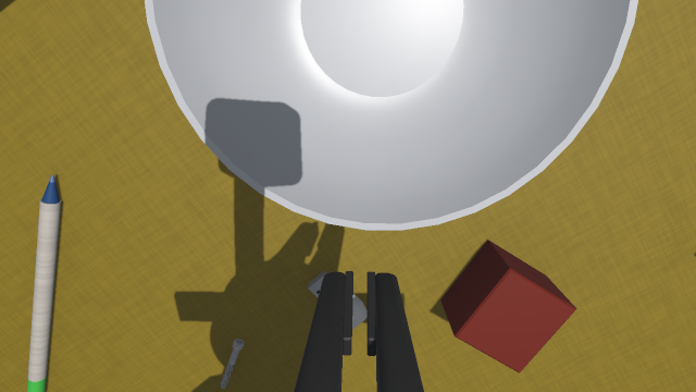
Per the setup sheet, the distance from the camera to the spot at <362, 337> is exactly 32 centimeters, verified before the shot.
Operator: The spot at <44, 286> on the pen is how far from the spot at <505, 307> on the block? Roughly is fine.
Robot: 31 centimeters
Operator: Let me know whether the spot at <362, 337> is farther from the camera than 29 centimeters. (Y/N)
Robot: Y
